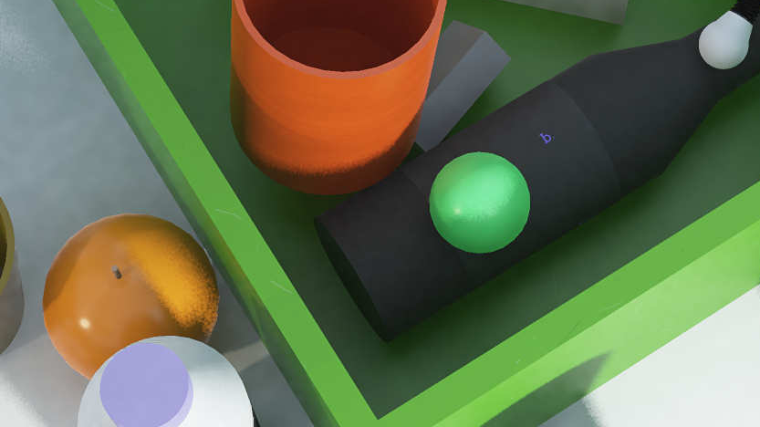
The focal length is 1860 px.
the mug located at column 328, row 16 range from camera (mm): 794
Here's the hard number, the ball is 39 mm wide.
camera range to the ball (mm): 721
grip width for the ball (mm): 39
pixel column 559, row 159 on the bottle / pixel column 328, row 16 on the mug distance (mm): 118
